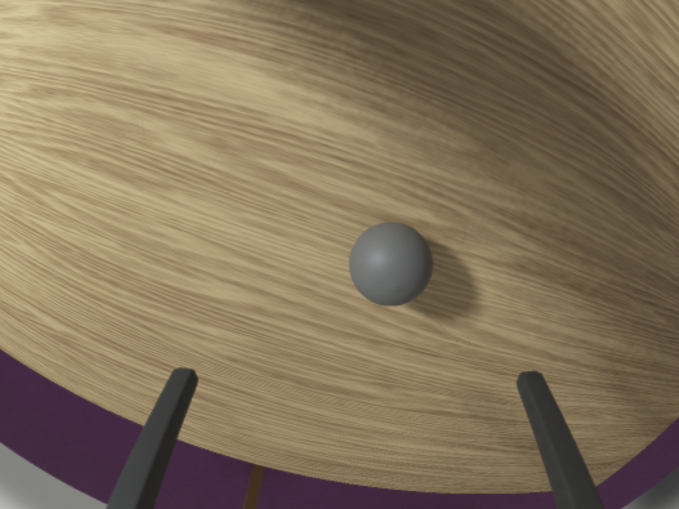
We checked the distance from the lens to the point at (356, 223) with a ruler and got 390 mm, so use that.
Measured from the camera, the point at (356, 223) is 390 mm away.
